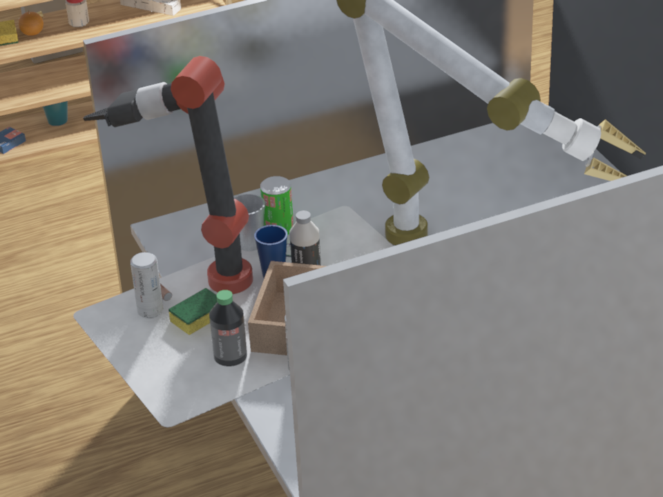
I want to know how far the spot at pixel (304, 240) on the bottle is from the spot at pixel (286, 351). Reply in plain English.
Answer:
Measured point to point, the spot at pixel (304, 240) on the bottle and the spot at pixel (286, 351) are 0.26 meters apart.
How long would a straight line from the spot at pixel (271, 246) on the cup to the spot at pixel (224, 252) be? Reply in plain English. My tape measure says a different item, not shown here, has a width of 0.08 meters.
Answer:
Straight-line distance, the spot at pixel (271, 246) on the cup to the spot at pixel (224, 252): 0.1 meters.
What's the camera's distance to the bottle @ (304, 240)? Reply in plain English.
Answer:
The bottle @ (304, 240) has a depth from the camera of 3.38 meters.
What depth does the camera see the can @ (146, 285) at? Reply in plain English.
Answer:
The camera sees the can @ (146, 285) at a depth of 3.31 meters.
